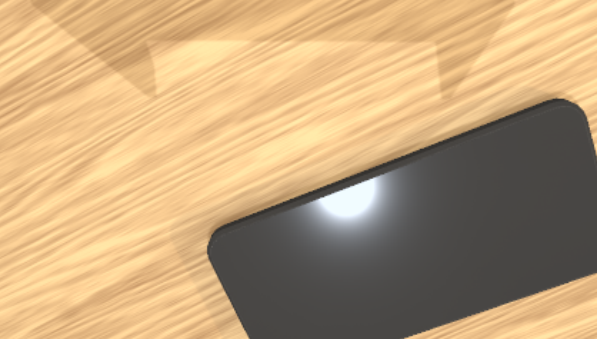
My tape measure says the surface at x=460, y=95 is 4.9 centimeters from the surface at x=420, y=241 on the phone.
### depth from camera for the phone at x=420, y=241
19.8 centimeters

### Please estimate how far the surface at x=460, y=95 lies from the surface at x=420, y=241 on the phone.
4.9 centimeters

